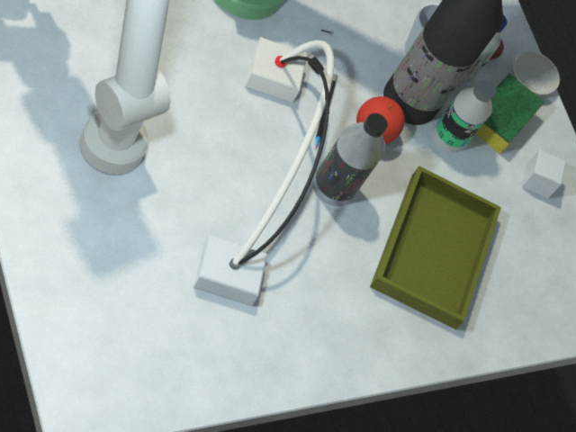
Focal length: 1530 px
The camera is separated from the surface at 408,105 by 2.25 meters.
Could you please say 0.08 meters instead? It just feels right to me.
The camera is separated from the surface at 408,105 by 2.25 meters.
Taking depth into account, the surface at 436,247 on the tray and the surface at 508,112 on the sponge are 0.26 meters apart.
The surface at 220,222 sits 2.09 meters from the camera.
